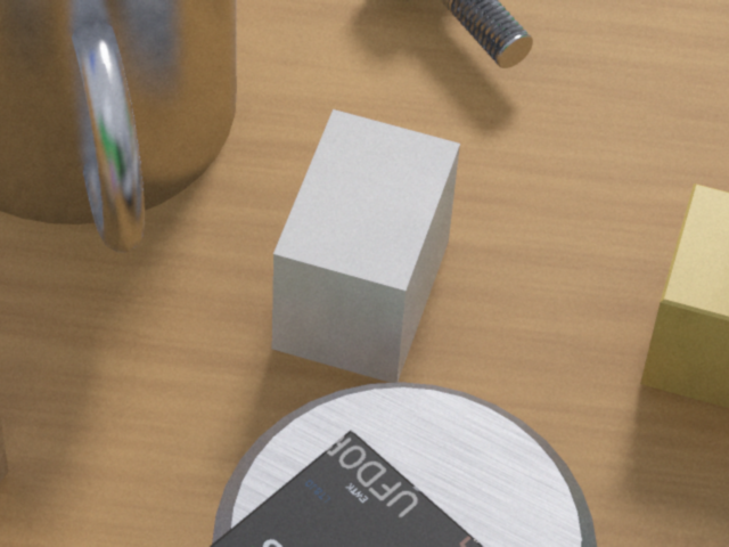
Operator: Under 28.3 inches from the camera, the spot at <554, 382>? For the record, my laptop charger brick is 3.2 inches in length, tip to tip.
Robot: Yes.
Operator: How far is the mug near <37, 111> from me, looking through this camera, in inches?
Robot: 23.3
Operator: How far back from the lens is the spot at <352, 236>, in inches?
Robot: 22.9
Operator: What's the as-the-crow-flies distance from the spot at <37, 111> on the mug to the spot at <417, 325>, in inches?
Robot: 4.2
